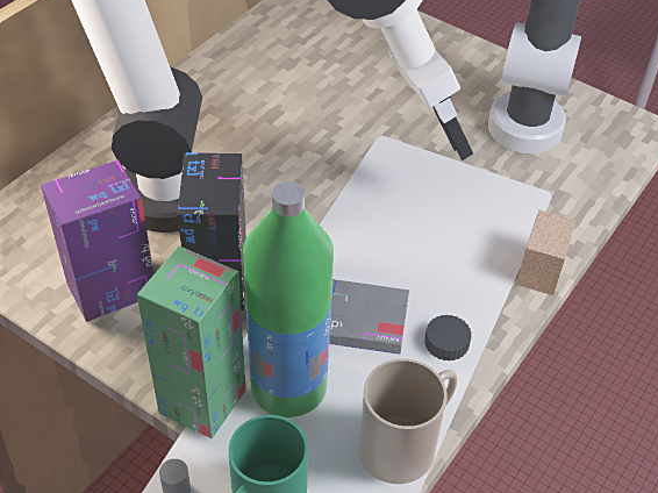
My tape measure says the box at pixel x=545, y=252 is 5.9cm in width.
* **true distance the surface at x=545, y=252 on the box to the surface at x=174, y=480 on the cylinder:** 65.6cm.
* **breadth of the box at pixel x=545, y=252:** 5.9cm.
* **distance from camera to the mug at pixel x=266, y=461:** 134.6cm.
